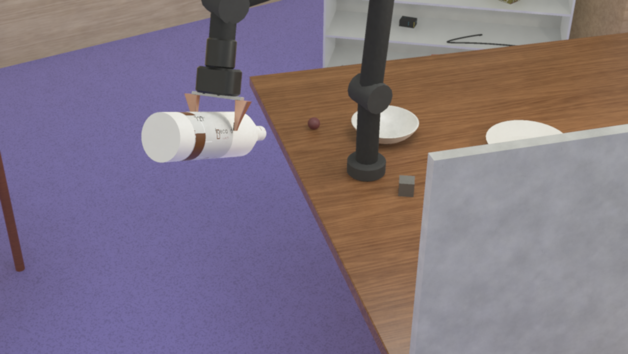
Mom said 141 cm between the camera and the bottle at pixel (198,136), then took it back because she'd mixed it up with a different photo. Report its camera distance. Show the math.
True span ≈ 8.5 cm
Endpoints: (203, 112), (203, 159)
Span in the image = 159 − 112 = 47 px
Focal length ≈ 880 px
Distance = focal length × true span / span in the image = 880 × 8.5 / 47 = 159.1 cm
